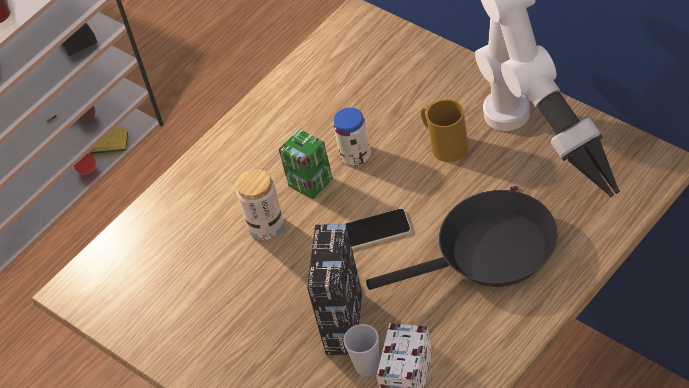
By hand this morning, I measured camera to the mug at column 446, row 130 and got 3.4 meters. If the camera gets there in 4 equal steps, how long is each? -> 0.85 meters
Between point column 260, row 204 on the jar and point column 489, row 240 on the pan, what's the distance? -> 0.48 meters
